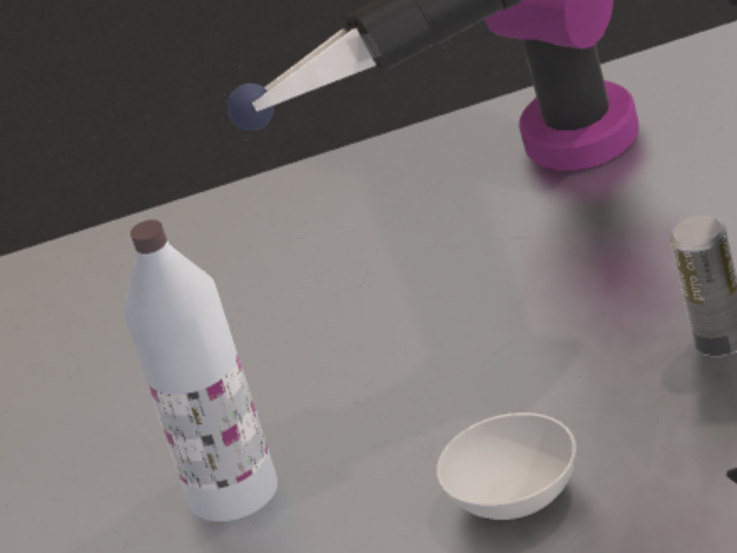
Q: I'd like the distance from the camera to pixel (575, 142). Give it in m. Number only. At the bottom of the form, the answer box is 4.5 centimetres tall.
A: 3.86
